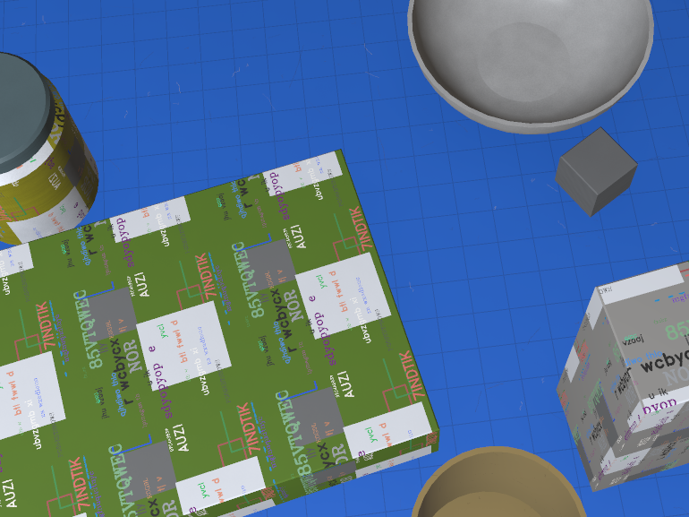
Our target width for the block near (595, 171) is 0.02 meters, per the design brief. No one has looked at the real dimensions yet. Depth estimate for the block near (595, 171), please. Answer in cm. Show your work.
Actual span ~ 4.5 cm
Endpoints: (570, 195), (621, 147)
Span in the image = sqrt((621 - 570)**2 + (195 - 147)**2) = 70 px
Focal length ~ 1190 px
Distance from the camera = focal length * actual span / span in the image = 1190 * 4.5 / 70 = 76.5 cm
